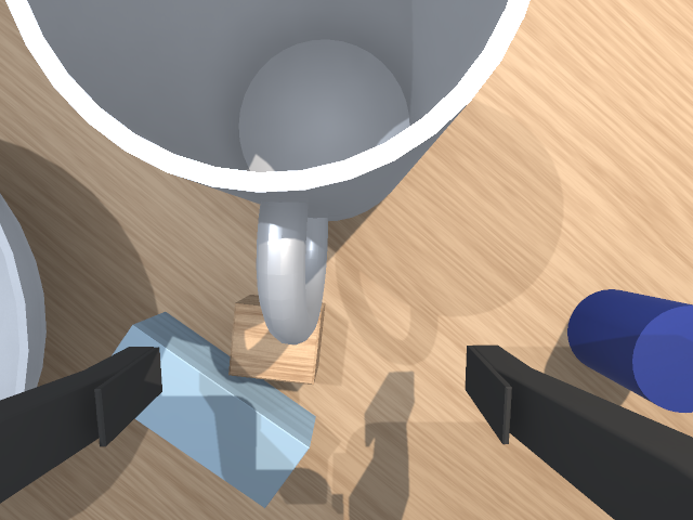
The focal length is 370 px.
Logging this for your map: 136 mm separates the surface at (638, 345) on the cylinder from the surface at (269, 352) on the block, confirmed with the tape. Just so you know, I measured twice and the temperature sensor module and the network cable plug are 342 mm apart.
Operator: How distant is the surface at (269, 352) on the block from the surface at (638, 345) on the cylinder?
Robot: Based on your figure, 136 mm.
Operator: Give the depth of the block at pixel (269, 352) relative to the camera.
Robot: It's 148 mm away.
